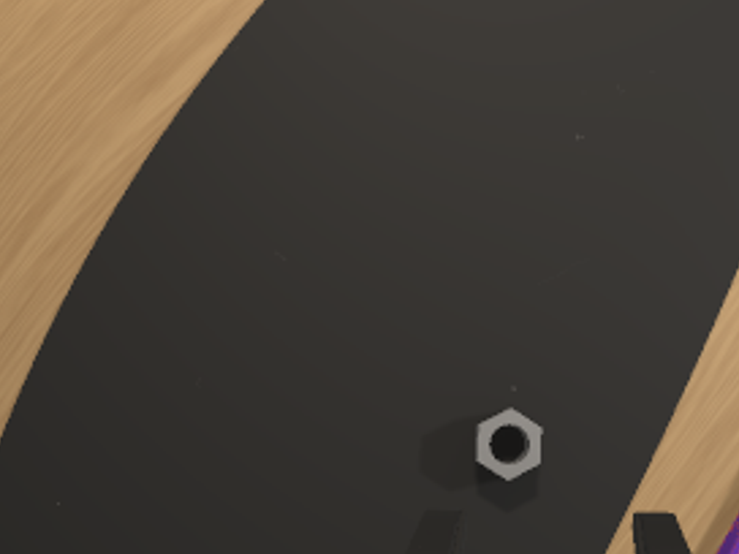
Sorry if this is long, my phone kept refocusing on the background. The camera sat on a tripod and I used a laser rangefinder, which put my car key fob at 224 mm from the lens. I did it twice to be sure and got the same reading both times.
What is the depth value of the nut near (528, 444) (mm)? approx. 254 mm
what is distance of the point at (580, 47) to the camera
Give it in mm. approx. 306 mm
